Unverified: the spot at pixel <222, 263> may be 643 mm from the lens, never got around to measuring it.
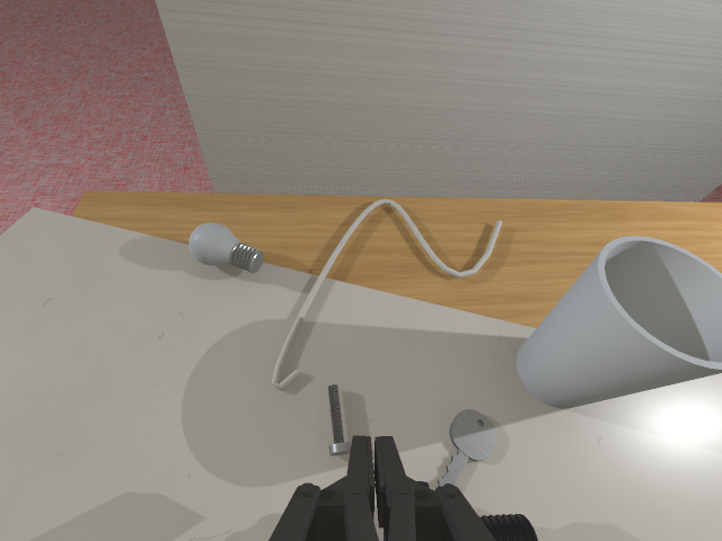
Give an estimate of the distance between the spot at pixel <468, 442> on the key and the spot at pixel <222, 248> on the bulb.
about 192 mm

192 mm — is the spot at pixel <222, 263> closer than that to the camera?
no

